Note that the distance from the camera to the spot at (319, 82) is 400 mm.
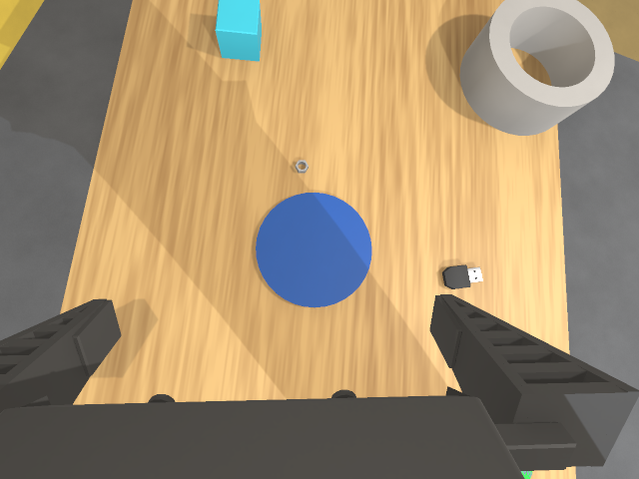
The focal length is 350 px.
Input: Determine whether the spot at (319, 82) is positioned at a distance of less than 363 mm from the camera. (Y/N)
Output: N.
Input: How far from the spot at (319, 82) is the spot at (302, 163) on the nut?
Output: 103 mm.
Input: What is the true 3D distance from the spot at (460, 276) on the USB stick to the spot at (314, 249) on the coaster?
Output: 156 mm.
